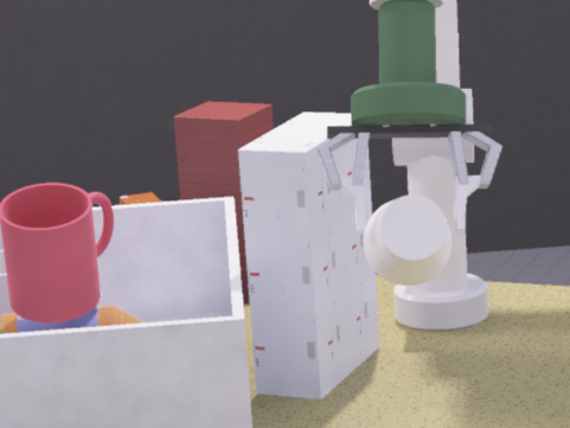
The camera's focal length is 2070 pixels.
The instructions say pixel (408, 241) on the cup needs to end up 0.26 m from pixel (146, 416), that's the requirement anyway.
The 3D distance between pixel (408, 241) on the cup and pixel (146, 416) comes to 0.37 m.
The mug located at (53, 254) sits 1.81 m from the camera.
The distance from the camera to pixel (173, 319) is 2.09 m.
